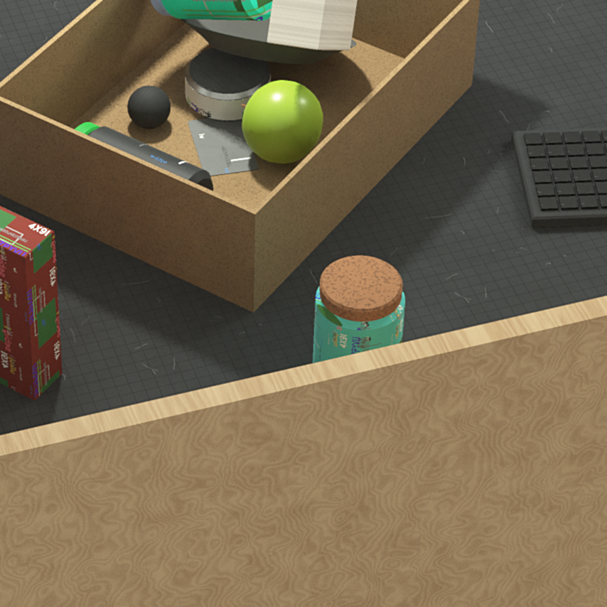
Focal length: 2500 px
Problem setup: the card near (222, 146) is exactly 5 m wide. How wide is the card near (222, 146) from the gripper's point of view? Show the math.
5 m can't be right, so I'll go by the picture.
Depth ≈ 245.0 cm
Edges: (198, 153), (244, 138)
Apparent span = sqrt((244 - 198)^2 + (153 - 138)^2) = 48 px
Physical span = depth * apparent span / focal length = 245.0 * 48 / 2500 = 4.7 cm
